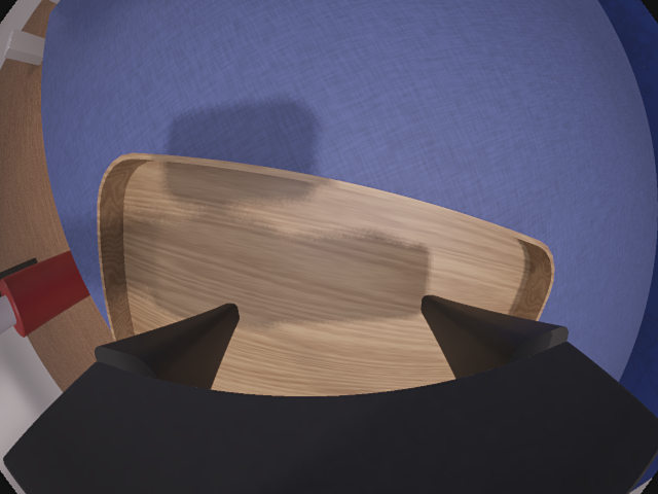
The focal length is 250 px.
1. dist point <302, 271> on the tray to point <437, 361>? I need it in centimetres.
~10.1 cm
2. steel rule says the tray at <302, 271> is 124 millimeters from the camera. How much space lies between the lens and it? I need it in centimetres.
12.4 cm
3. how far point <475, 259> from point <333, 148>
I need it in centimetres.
~9.7 cm
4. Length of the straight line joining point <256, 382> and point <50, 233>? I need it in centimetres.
~240.1 cm
